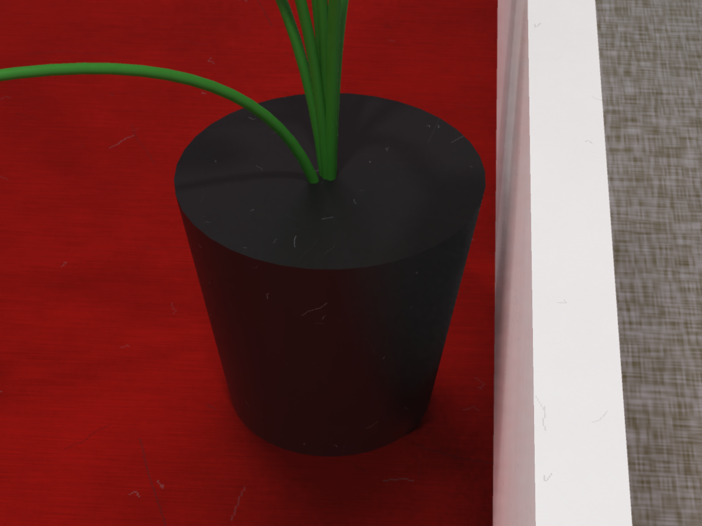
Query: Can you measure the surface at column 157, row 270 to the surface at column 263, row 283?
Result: 168 mm.
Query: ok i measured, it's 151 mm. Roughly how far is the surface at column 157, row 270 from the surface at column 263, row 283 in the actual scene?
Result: 151 mm.
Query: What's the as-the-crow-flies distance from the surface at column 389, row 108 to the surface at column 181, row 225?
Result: 138 mm.
